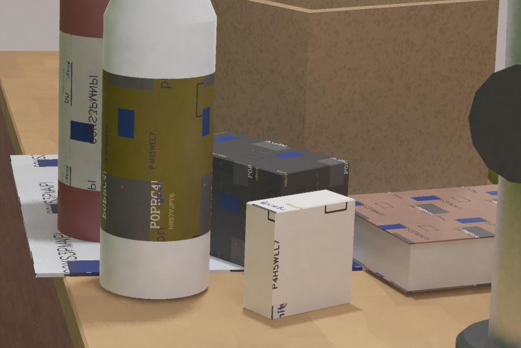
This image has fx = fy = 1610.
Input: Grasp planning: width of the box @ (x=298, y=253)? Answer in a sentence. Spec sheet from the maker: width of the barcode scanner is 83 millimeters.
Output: The box @ (x=298, y=253) has a width of 75 millimeters.
